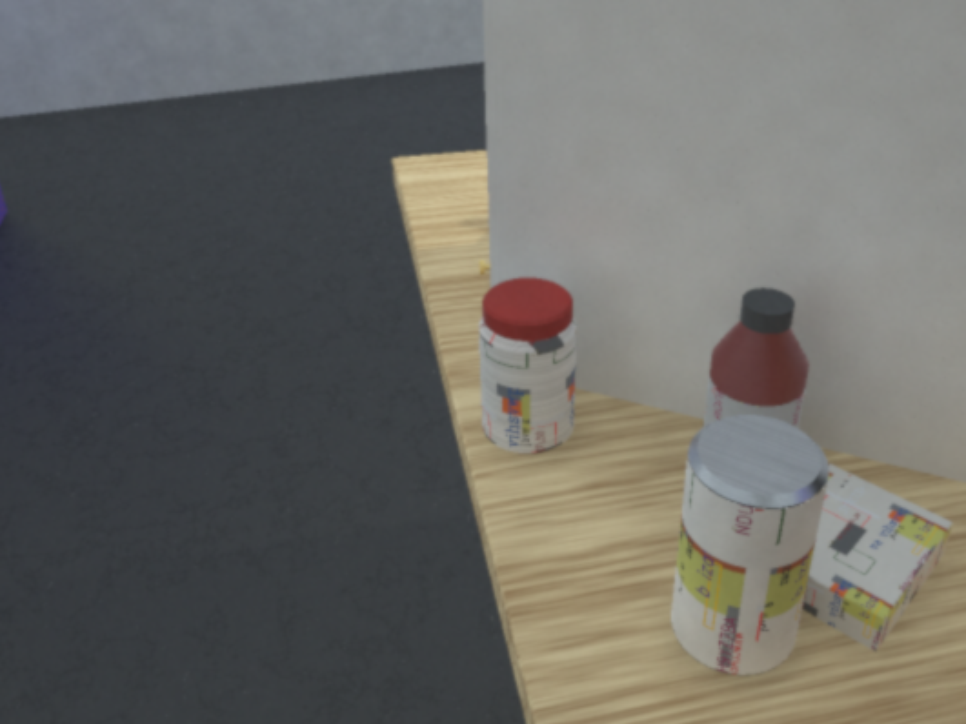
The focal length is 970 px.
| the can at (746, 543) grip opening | 64 mm |
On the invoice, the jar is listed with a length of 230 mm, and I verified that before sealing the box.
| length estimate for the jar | 230 mm |
